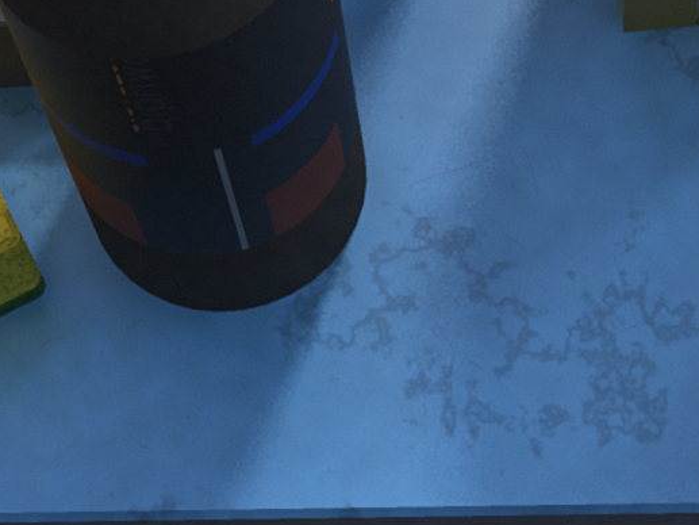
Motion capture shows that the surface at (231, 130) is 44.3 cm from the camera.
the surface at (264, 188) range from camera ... 47 cm.
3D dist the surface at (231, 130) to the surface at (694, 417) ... 12.1 cm.
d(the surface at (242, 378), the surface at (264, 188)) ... 5.8 cm.
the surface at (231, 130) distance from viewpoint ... 44.3 cm.
